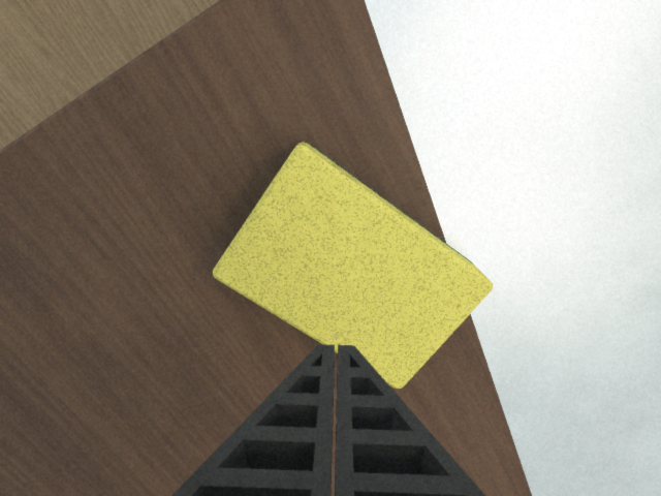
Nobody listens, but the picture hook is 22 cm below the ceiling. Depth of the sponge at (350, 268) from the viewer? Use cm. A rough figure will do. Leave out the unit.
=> 18
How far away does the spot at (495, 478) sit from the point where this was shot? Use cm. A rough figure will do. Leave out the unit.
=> 26
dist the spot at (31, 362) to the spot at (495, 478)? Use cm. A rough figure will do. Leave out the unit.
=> 30
